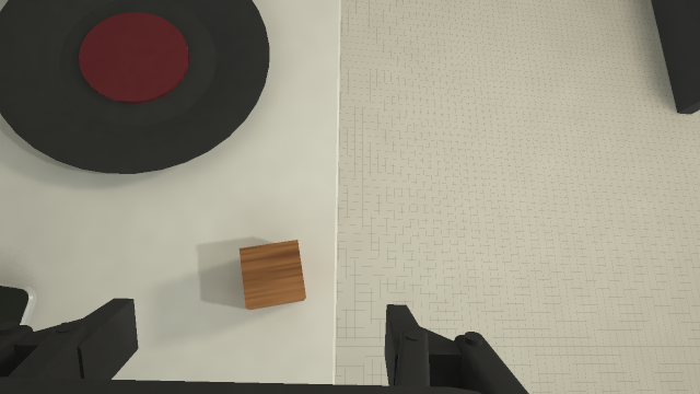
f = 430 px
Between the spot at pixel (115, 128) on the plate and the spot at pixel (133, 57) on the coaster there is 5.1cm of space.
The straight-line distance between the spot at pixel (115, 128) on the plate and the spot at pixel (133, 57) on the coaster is 5.1cm.
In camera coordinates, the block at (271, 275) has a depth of 23cm.
